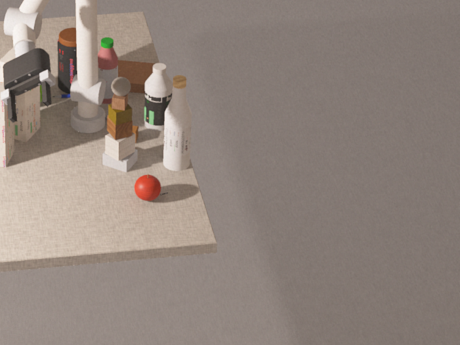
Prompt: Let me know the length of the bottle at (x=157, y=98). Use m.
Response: 0.17 m

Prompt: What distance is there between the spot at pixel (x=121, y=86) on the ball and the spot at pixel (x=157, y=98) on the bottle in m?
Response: 0.21 m

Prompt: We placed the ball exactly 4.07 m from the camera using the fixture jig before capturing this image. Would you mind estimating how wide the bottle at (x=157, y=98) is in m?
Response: 0.06 m

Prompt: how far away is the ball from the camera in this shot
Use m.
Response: 4.07 m

